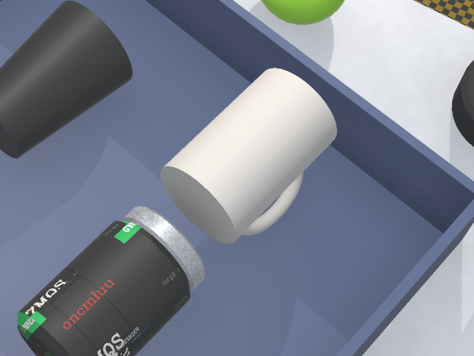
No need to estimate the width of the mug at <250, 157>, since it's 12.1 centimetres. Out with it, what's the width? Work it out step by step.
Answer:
True size ≈ 12.1 cm (as stated)
There's nothing to calculate: the width is 12.1 cm.
